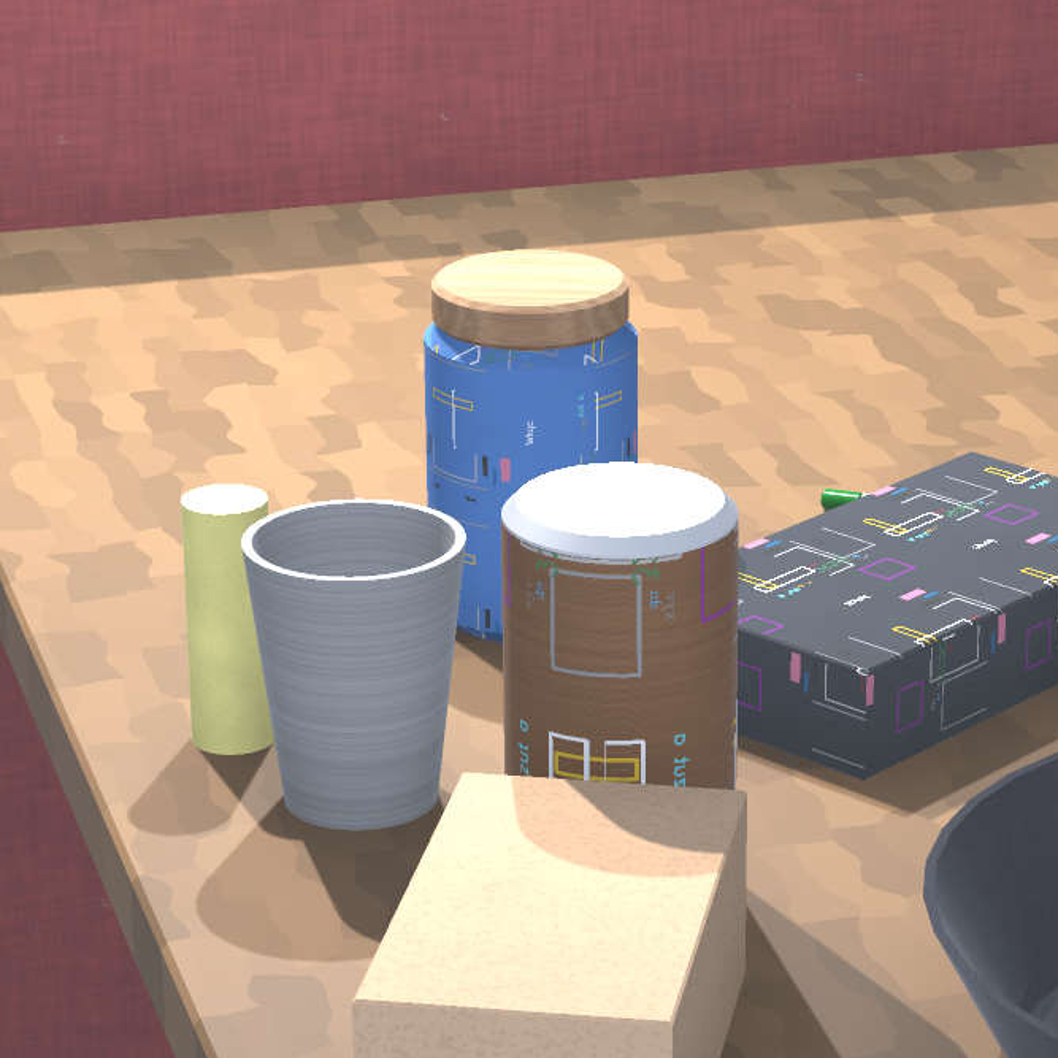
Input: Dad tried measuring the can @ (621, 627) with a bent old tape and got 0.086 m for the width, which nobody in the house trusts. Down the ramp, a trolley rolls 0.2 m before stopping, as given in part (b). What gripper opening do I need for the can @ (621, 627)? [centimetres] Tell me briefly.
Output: Edge to edge, the can @ (621, 627) spans 6.5 centimeters.
